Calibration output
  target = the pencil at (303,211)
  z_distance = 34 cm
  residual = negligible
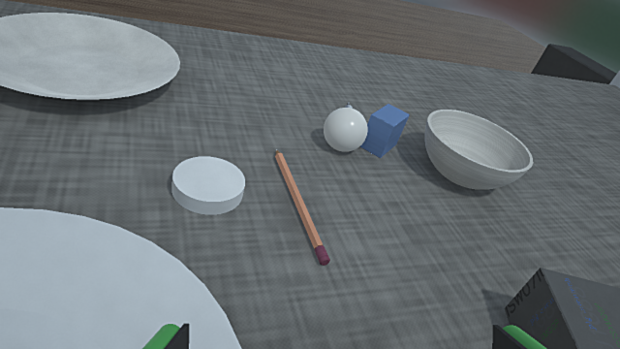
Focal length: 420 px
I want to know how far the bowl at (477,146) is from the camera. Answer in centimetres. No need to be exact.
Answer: 49 cm.
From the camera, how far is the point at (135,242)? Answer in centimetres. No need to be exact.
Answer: 25 cm.
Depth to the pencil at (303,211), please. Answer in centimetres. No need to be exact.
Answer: 34 cm.
